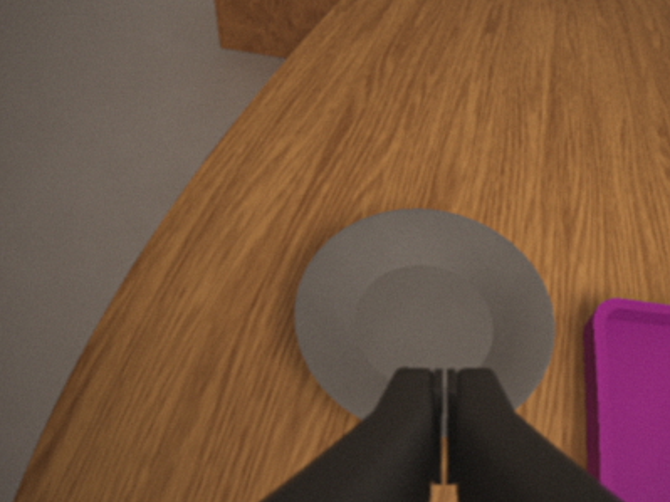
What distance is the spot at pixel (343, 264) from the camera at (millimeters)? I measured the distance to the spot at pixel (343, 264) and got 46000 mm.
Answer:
I think there's been a mix-up: it looks like 278 mm, not 46000 mm.
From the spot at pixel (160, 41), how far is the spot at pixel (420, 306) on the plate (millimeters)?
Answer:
1803 mm
